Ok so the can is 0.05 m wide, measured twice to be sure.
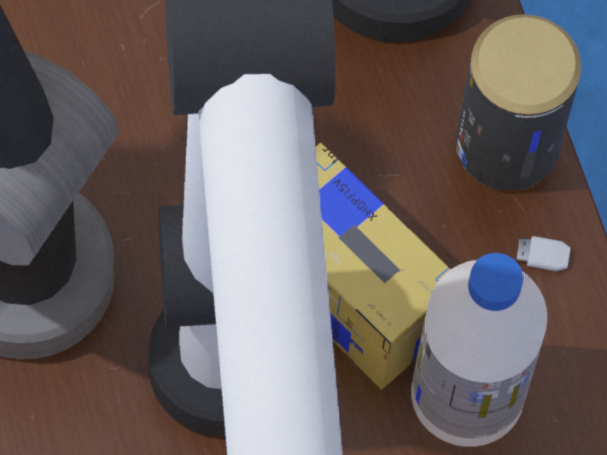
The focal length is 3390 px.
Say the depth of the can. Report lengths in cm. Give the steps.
Real size ≈ 5.0 cm (given)
Edge pixels: (465, 88), (569, 116)
Size in the image = √((569 - 465)² + (116 - 88)²) = 108 px
Distance = focal length · real size / size in the image = 3390 · 5.0 / 108 = 156.9 cm
